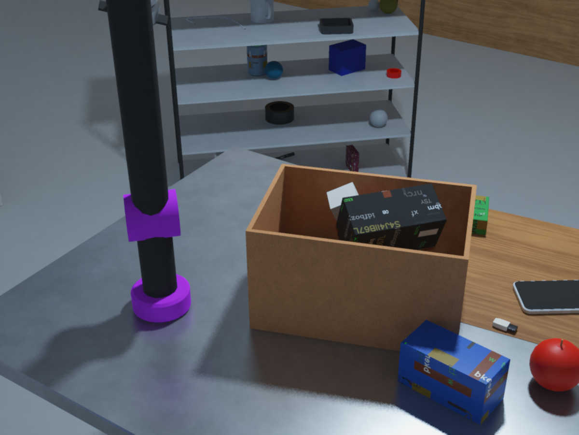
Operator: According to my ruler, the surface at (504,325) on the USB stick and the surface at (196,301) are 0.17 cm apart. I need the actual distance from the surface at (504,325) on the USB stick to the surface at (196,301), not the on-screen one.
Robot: Roughly 46.3 cm. The 0.17 cm figure must have the wrong number or unit.
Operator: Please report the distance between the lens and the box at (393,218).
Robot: ~113.1 cm
